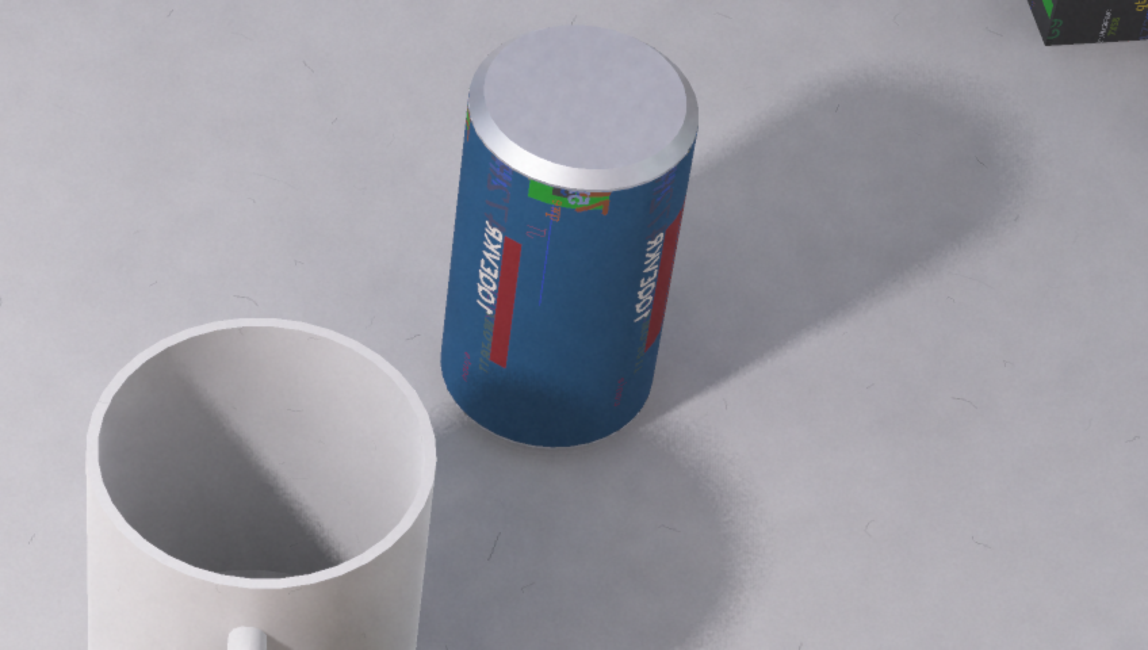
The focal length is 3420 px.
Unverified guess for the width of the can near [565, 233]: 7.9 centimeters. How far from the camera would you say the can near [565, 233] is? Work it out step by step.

Actual size ≈ 6.5 cm
Endpoints: (455, 225), (676, 249)
Apparent size = √((676 - 455)² + (249 - 225)²) = 222 px
Distance from the camera = focal length · actual size / apparent size = 3420 · 6.5 / 222 = 100.1 cm
